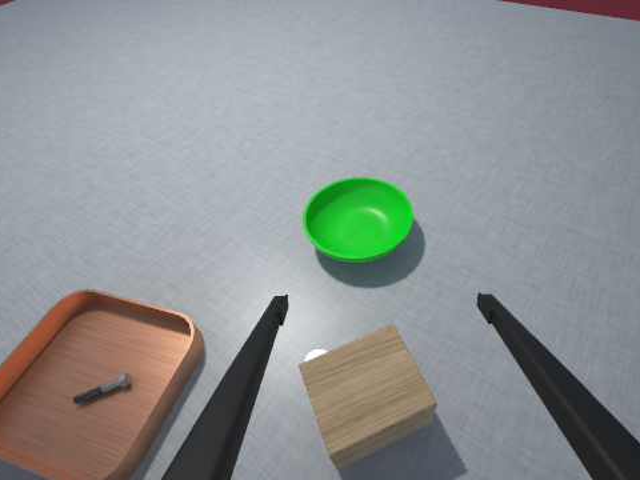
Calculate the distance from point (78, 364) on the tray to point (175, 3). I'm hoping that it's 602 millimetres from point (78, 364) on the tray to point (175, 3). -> 831 millimetres
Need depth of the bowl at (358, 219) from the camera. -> 378 millimetres
